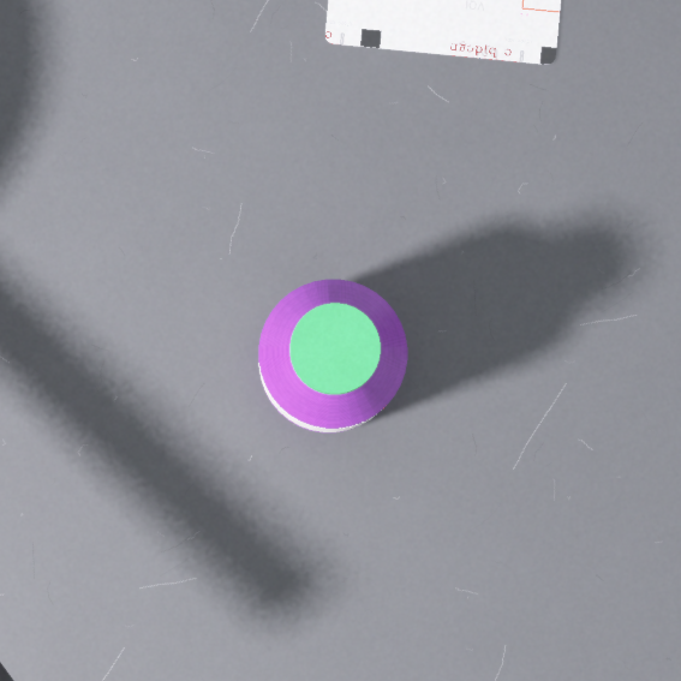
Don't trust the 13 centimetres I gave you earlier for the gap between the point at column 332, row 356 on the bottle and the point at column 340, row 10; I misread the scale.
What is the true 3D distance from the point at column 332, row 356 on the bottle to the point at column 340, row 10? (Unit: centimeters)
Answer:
16.9
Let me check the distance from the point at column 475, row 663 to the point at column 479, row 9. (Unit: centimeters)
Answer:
24.2
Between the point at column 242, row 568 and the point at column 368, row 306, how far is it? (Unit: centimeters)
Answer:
13
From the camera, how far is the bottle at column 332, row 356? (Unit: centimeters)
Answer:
92.9
